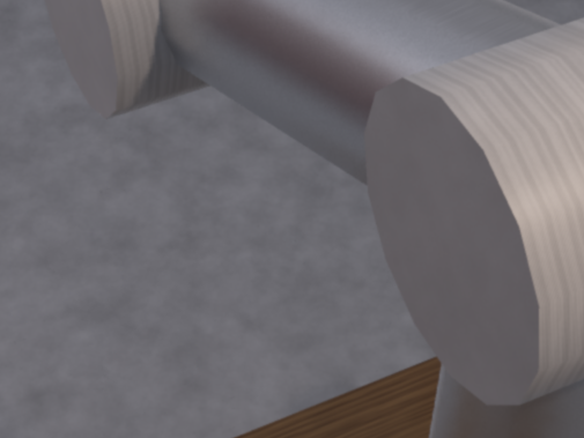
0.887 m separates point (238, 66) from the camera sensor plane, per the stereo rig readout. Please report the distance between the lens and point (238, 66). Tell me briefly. It's 0.887 m.
